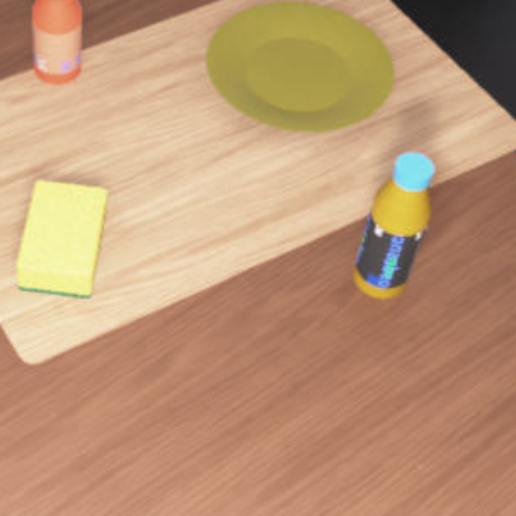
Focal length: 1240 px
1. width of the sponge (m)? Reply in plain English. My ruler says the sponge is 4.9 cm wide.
The physical width of the sponge comes out to 0.049 metres.
